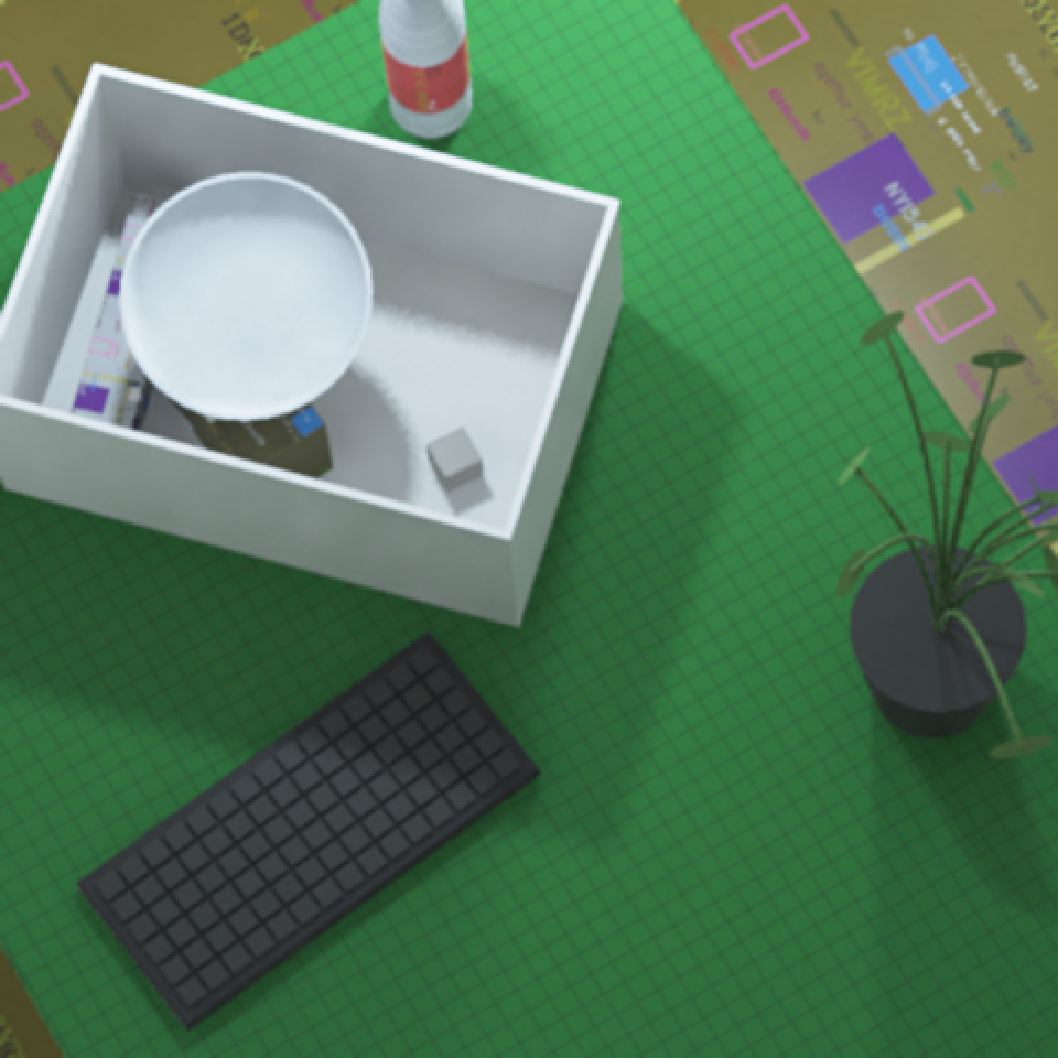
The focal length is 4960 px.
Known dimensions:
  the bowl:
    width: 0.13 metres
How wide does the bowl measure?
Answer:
0.13 metres
